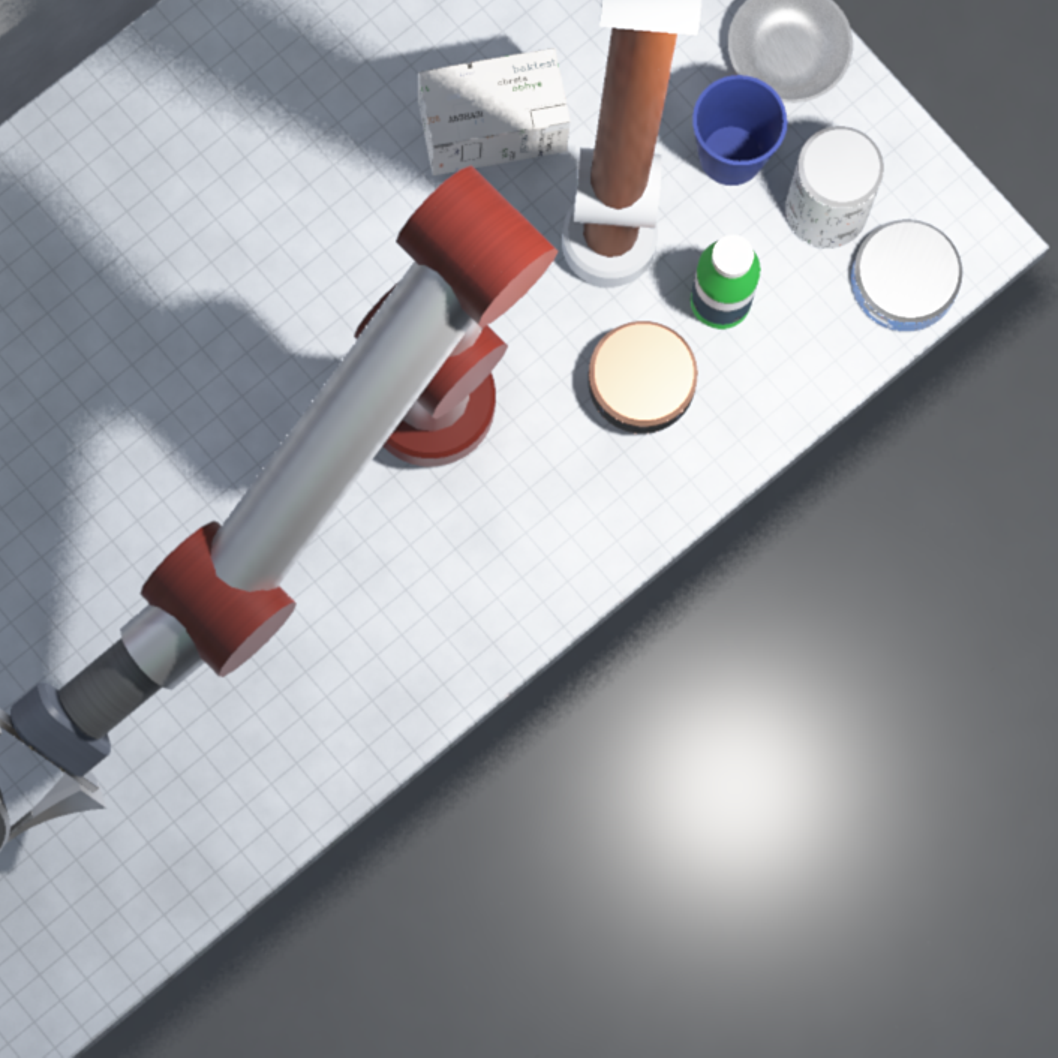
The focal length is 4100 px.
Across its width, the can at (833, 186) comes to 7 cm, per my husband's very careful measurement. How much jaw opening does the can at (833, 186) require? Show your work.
Actual span = 7.0 cm, as given
Answer: 7.0 cm
